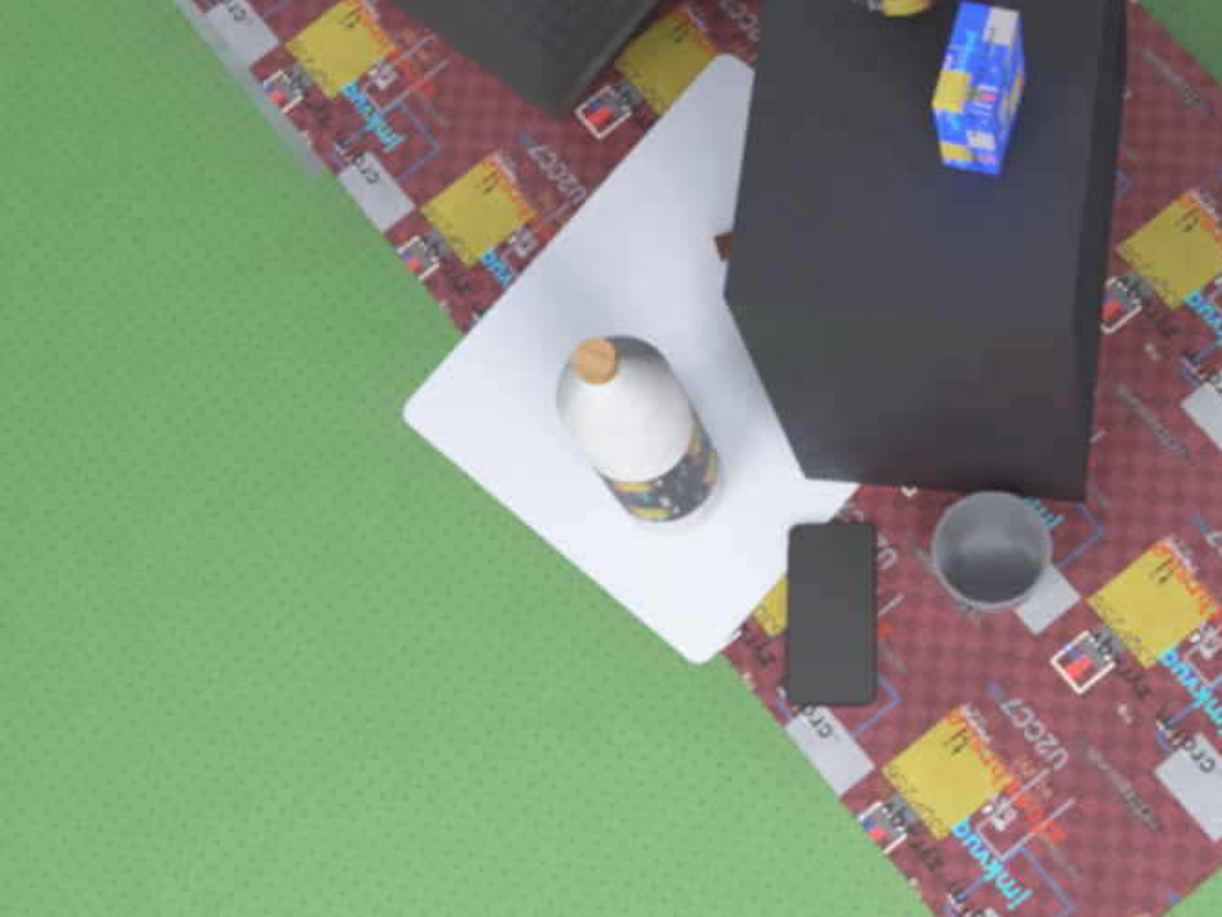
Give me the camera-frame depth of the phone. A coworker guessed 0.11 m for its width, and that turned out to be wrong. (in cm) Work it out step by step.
Actual size ≈ 7.0 cm
Opposite edges: (787, 614), (877, 614)
Size in pixels = 877 − 787 = 90 px
Focal length ≈ 2600 px
Depth = focal length × actual size / size in pixels = 2600 × 7.0 / 90 = 202.2 cm
